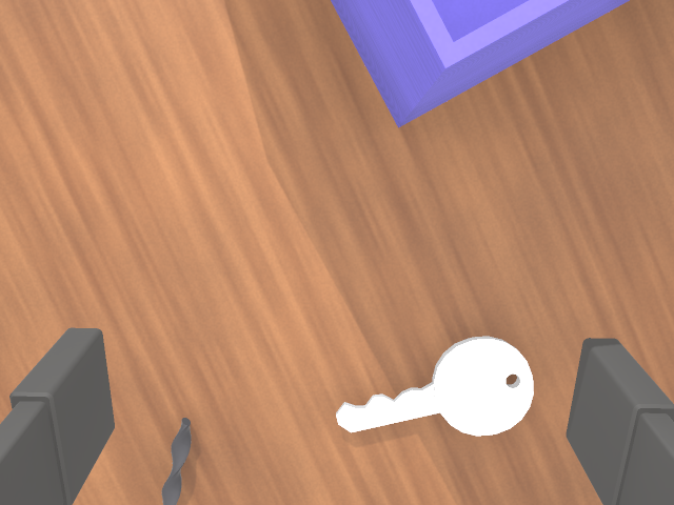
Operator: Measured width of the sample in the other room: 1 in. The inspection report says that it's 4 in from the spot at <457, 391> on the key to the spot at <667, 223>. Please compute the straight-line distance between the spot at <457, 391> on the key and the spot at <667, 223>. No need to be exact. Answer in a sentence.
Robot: The straight-line distance between the spot at <457, 391> on the key and the spot at <667, 223> is 4 in.
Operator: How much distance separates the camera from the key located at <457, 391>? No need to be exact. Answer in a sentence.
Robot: The distance from the camera to the key located at <457, 391> is 9 in.
